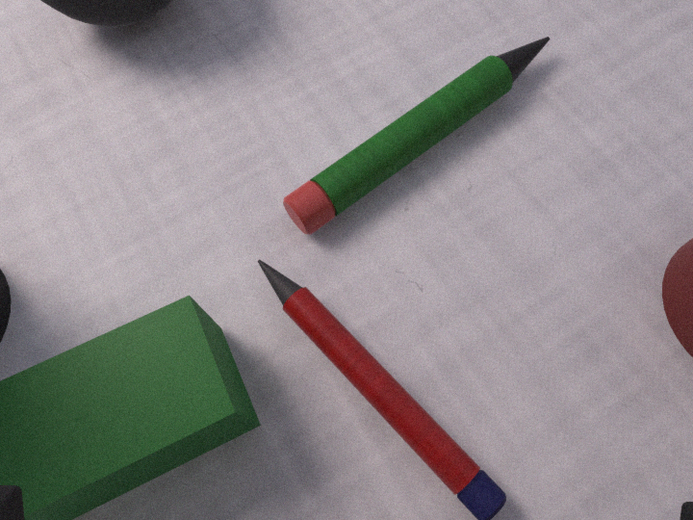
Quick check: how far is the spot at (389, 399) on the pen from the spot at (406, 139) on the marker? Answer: 0.083 meters
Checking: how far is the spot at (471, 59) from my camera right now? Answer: 0.202 meters
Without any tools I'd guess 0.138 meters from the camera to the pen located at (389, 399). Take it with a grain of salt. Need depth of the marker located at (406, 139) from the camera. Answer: 0.172 meters
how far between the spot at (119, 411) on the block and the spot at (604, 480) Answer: 0.128 meters
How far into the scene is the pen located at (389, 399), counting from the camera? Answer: 0.145 meters
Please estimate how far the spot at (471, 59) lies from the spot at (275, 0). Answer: 0.084 meters
